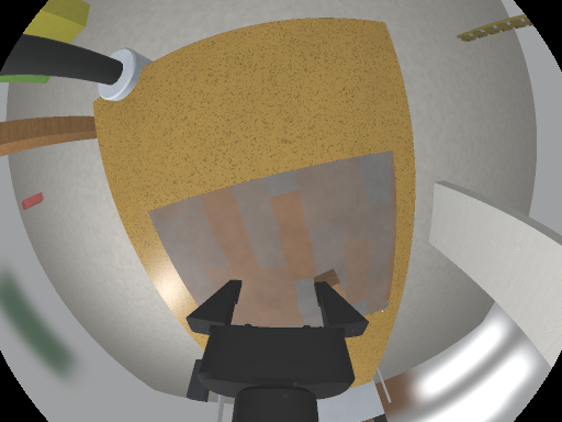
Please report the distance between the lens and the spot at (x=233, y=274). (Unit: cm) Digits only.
31.2
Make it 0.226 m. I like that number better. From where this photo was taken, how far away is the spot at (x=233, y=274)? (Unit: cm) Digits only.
31.2
